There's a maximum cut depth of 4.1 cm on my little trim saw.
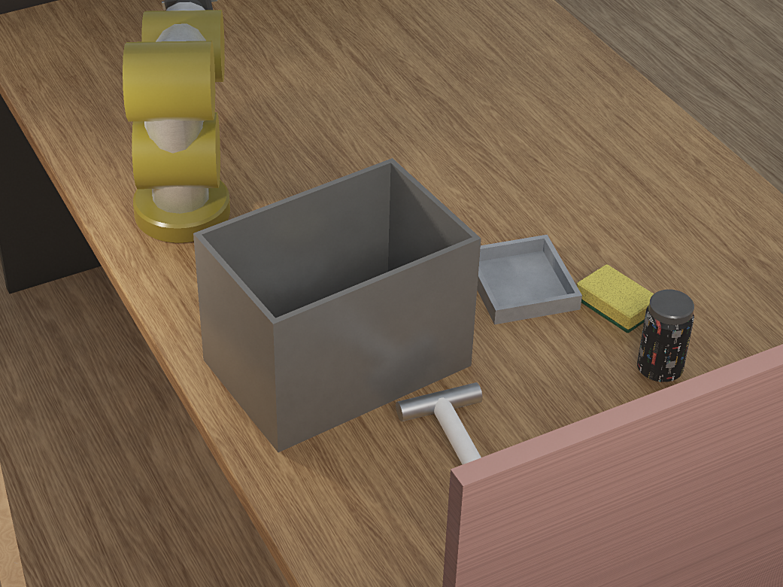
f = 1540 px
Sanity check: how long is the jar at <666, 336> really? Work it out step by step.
Depth ~ 200.7 cm
Opposite edges: (656, 381), (675, 289)
Apparent size = sqrt((675 - 656)**2 + (381 - 289)**2) = 94 px
Physical size = depth * apparent size / focal length = 200.7 * 94 / 1540 = 12.3 cm
